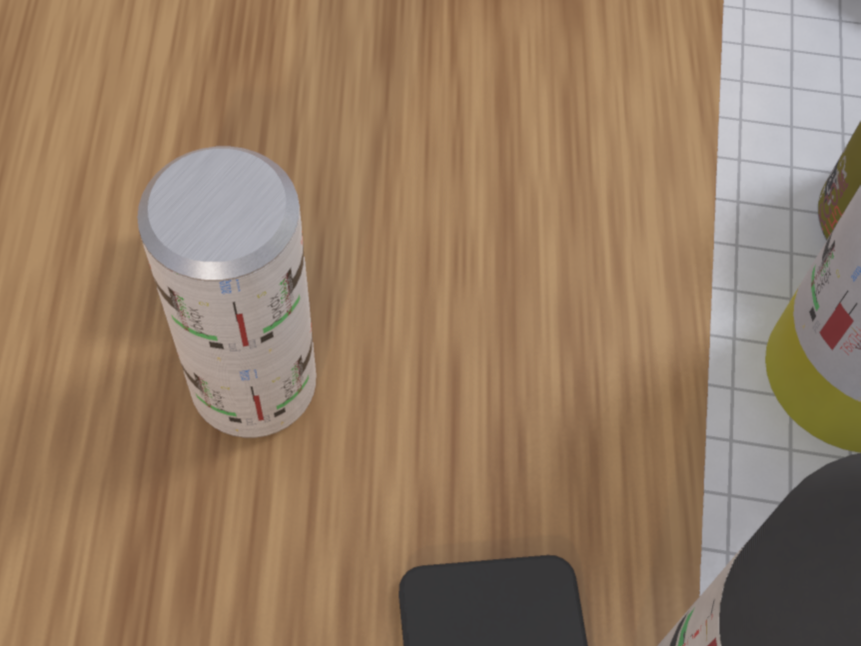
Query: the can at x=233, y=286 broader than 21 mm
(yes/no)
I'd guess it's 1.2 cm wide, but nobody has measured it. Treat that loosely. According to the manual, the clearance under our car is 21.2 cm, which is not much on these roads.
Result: yes
